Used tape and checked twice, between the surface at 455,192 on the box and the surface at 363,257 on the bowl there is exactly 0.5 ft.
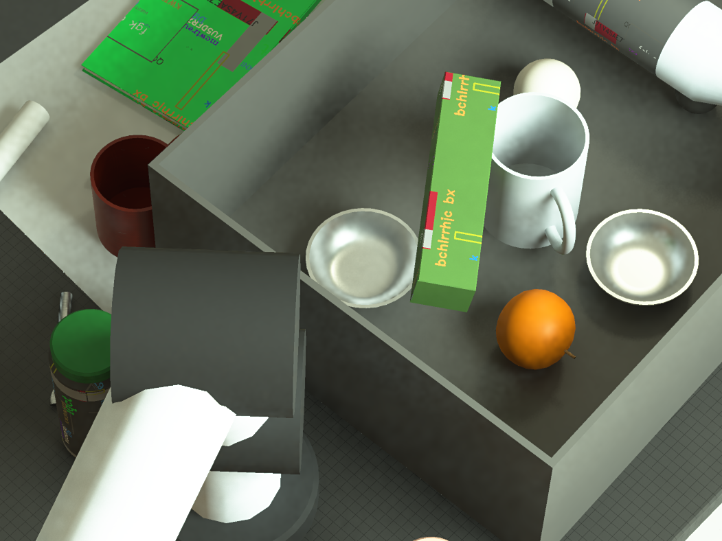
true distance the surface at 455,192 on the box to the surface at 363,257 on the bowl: 0.5 ft
